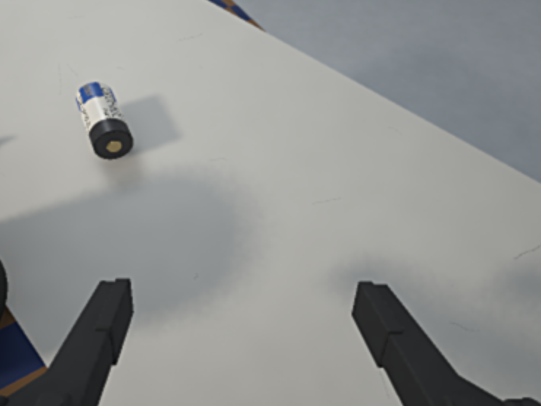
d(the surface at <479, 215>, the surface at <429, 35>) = 66 inches
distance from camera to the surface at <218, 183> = 9 inches
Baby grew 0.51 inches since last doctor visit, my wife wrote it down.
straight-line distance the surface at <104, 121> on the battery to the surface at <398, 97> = 54 inches
